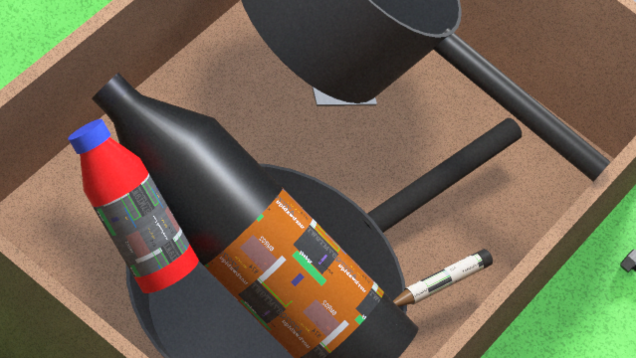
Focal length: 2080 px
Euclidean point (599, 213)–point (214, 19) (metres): 0.4
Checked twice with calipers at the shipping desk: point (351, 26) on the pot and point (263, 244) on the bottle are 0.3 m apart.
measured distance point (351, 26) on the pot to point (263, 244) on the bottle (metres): 0.3
